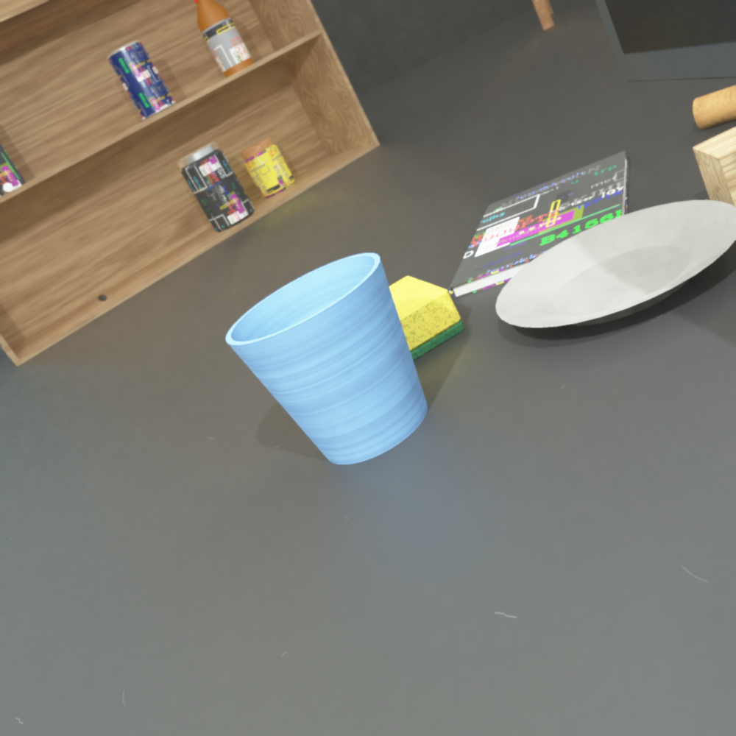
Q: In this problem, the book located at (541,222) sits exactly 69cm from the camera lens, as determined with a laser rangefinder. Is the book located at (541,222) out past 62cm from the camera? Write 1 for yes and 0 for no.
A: 1
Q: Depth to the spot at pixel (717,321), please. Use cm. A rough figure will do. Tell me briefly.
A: The distance between the lens and the spot at pixel (717,321) is 43cm.
